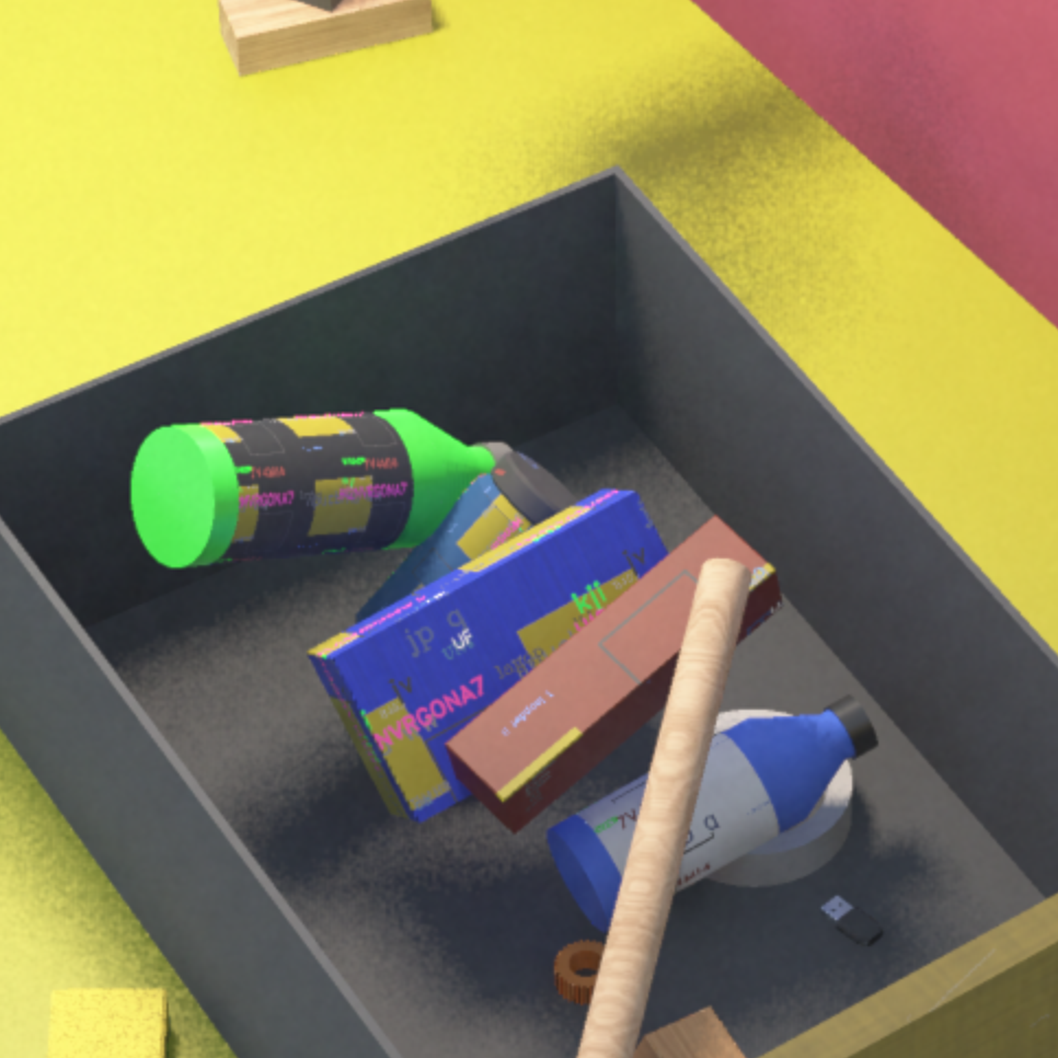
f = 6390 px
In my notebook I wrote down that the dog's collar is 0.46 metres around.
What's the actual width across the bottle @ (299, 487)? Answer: About 0.07 metres.
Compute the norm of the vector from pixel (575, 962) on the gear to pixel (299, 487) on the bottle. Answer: About 0.27 metres.
